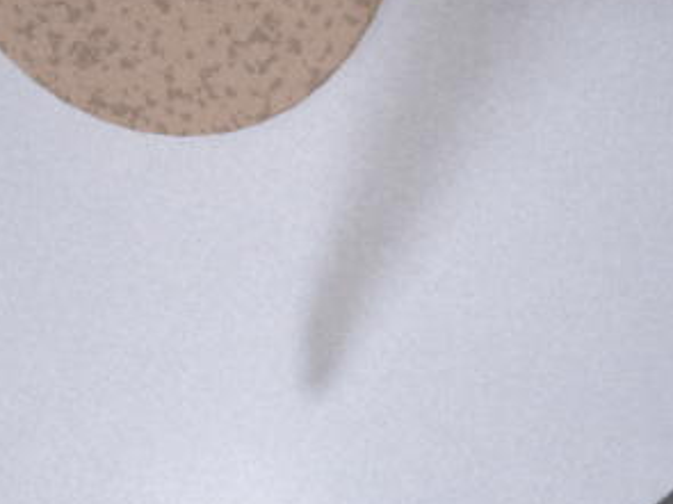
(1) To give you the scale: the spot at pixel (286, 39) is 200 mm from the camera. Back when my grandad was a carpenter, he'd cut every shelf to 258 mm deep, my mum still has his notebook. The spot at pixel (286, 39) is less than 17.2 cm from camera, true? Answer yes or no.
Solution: no
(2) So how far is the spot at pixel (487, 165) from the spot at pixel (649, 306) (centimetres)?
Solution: 6.4
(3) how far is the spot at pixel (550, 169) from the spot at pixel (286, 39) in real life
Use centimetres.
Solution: 7.9
